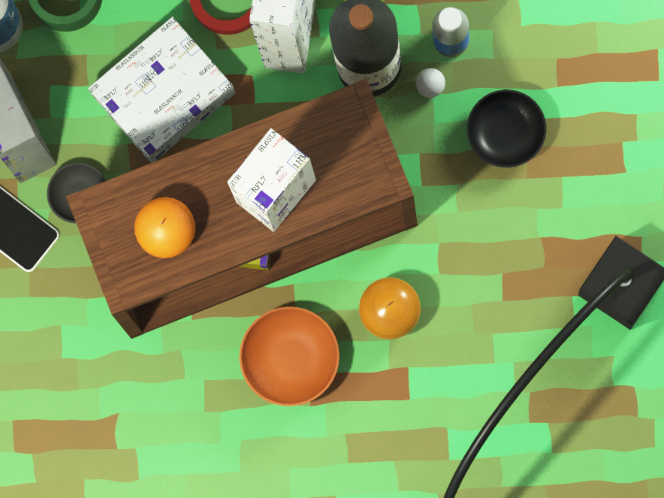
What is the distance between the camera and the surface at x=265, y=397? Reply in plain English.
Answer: In camera coordinates, the surface at x=265, y=397 has a depth of 4.65 metres.
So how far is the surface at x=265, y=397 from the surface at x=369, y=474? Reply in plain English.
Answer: In the real scene, the surface at x=265, y=397 and the surface at x=369, y=474 are separated by 0.17 metres, point to point.
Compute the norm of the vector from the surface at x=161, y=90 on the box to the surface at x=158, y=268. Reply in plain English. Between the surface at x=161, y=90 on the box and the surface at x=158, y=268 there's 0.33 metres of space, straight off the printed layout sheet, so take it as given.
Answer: A string stretched from the surface at x=161, y=90 on the box to the surface at x=158, y=268 would measure 0.33 metres.
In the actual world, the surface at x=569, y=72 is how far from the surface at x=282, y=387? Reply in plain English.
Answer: The Euclidean distance from the surface at x=569, y=72 to the surface at x=282, y=387 measures 0.57 metres.
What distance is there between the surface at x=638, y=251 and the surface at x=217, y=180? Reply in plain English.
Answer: Straight-line distance, the surface at x=638, y=251 to the surface at x=217, y=180: 0.57 metres.
